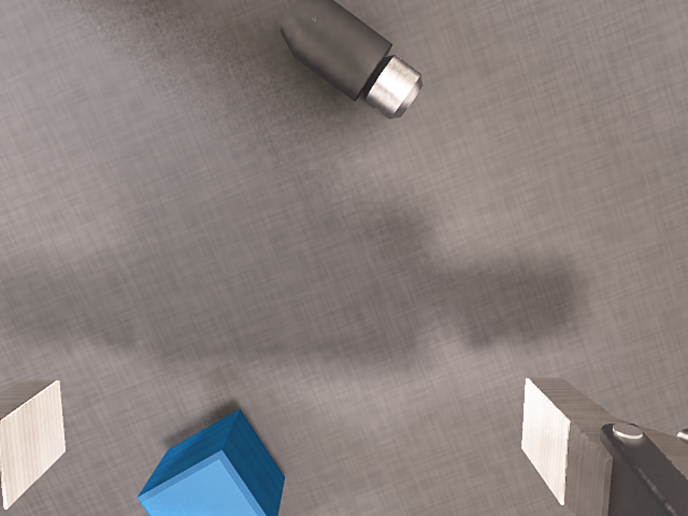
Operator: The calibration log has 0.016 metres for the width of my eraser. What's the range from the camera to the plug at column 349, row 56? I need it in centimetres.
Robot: 13.8 cm
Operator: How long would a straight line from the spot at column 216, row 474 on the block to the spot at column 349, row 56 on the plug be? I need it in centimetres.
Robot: 12.5 cm
